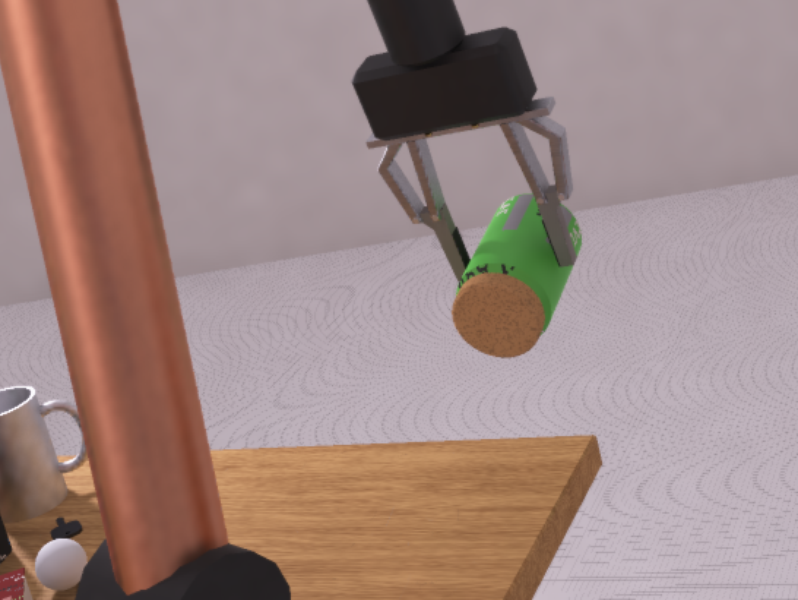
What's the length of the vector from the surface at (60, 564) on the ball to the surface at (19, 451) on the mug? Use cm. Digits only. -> 17.5
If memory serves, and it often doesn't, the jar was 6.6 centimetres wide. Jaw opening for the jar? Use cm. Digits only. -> 6.2
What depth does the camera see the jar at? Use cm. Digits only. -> 96.1
